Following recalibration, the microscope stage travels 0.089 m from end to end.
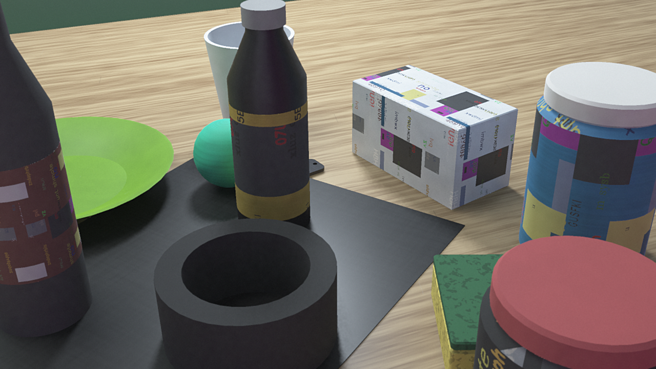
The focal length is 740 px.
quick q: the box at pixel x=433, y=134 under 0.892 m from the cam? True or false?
true
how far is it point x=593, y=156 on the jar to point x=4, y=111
~0.339 m
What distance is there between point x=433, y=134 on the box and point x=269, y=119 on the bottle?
~0.141 m
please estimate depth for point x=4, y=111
~0.39 m
